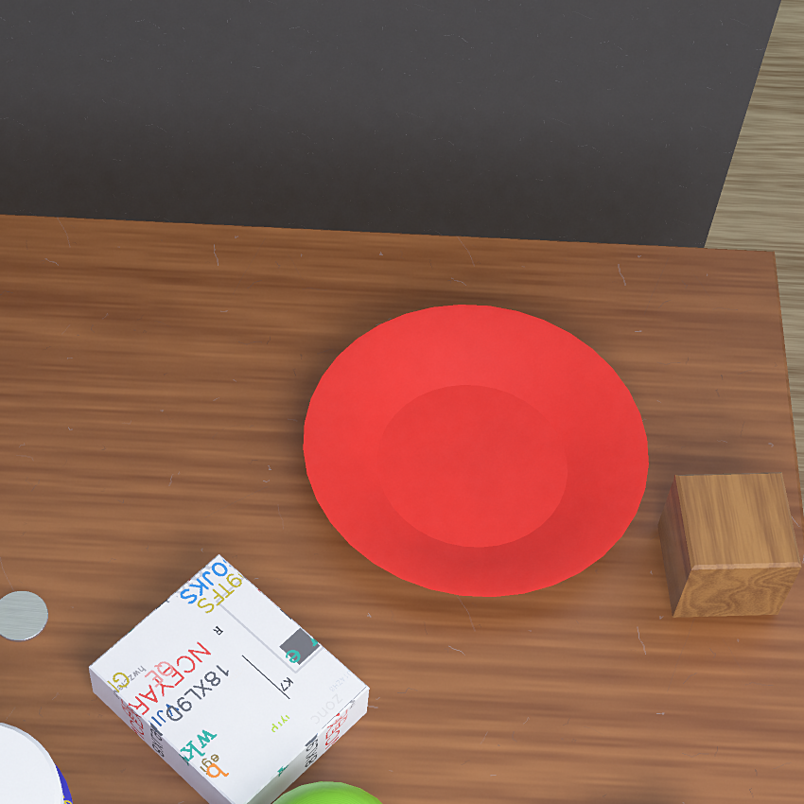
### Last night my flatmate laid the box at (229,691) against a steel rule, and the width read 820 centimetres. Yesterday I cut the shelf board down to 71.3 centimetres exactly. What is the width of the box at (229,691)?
That 820 centimetres doesn't fit this picture. I'd estimate 9.3 centimetres.

